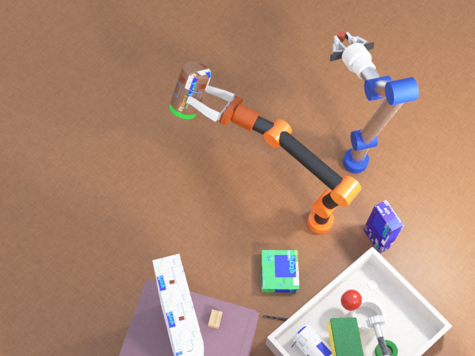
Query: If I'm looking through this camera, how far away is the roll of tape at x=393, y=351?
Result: 6.7 feet
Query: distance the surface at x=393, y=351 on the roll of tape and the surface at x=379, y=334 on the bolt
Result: 0.3 feet
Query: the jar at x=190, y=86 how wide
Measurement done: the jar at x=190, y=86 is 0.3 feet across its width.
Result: 0.3 feet
